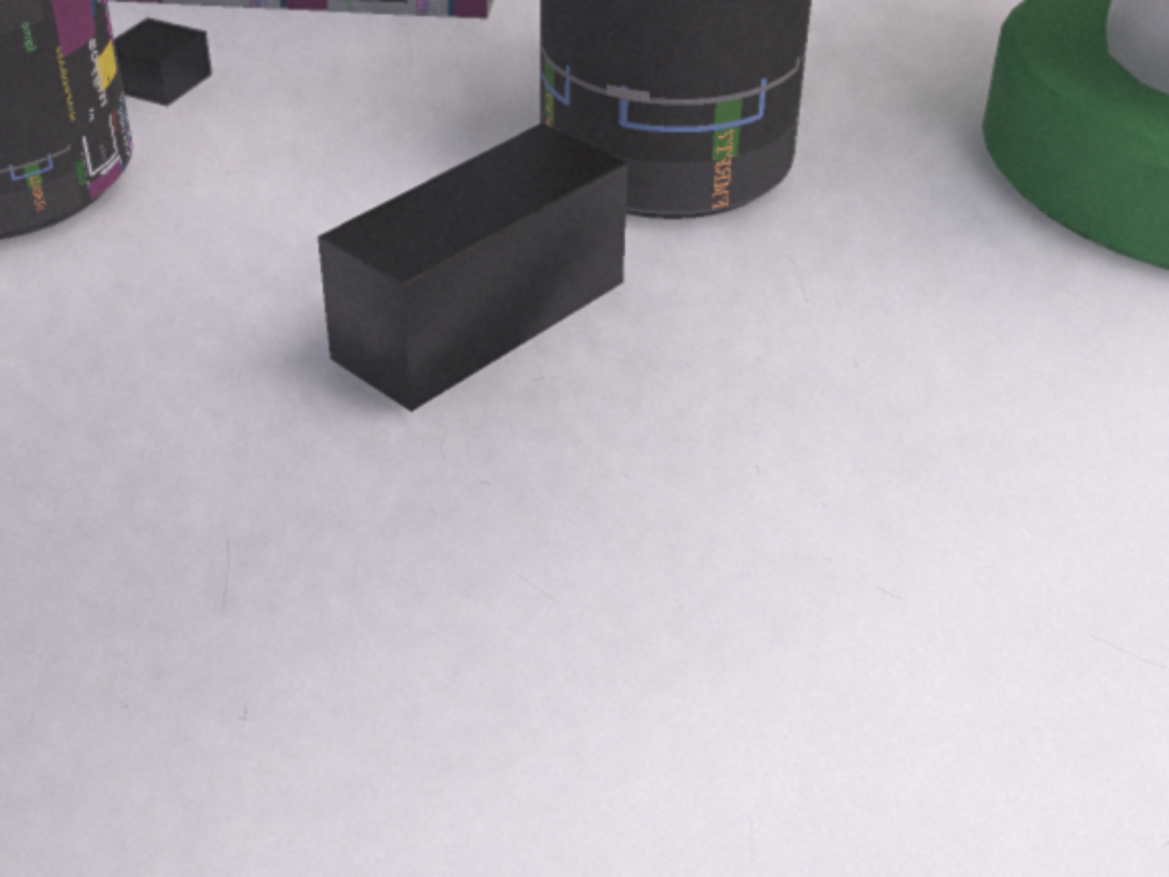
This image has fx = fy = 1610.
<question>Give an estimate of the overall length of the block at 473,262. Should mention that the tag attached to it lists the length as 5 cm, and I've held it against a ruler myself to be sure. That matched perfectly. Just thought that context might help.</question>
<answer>5 cm</answer>
